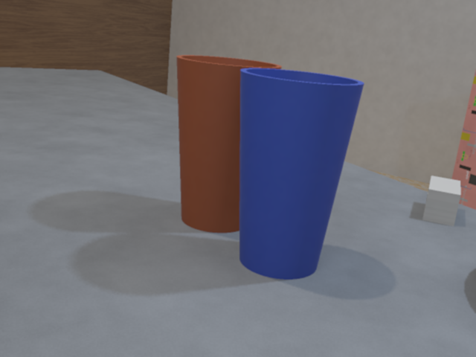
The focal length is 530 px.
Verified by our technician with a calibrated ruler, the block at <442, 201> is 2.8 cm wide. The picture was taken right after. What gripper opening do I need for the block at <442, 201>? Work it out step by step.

Actual size = 2.8 cm (given)
So the width is 2.8 cm.
